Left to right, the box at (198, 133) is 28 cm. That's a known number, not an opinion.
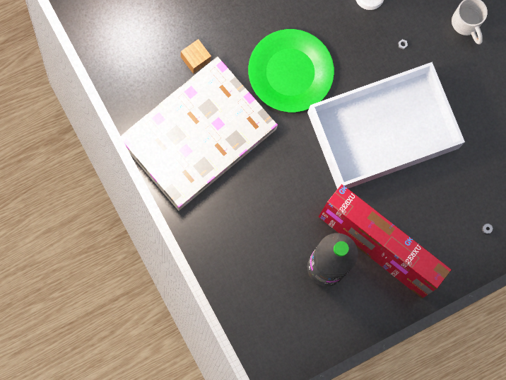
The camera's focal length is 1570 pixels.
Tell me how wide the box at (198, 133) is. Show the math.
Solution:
Physical span ≈ 28.0 cm (your figure)
So the width is 28.0 cm.
